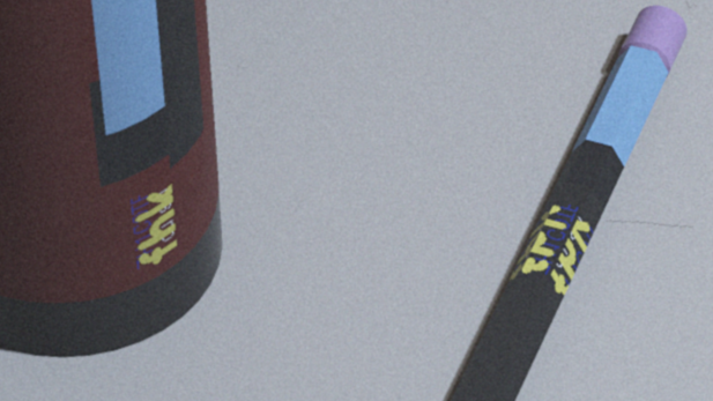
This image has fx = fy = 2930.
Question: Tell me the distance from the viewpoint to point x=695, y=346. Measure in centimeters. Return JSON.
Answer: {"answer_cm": 54.5}

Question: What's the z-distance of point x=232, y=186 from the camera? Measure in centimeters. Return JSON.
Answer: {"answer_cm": 57.7}

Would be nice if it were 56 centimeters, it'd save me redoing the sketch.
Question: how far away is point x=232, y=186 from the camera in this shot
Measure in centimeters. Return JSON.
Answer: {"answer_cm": 57.7}

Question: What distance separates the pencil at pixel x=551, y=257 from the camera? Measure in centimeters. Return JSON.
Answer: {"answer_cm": 54.8}

